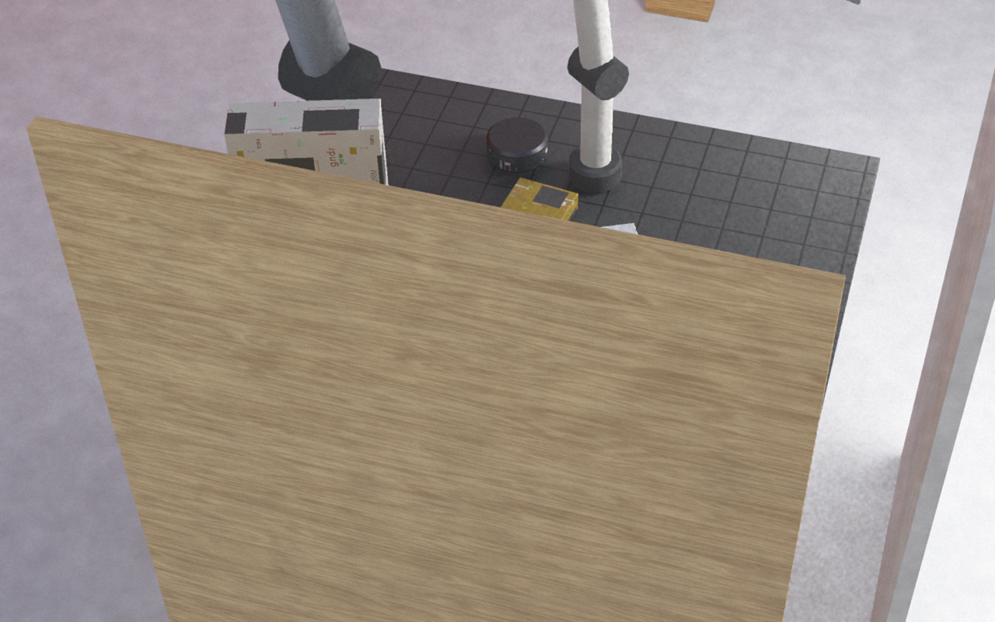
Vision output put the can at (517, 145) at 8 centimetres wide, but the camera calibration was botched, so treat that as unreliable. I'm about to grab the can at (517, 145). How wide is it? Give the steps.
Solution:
Depth: about 228.0 cm
Endpoints: (487, 145), (547, 145)
Apparent span = 547 - 487 = 60 px
Focal length: about 1670 px
Actual span = depth * apparent span / focal length = 228.0 * 60 / 1670 = 8.2 cm
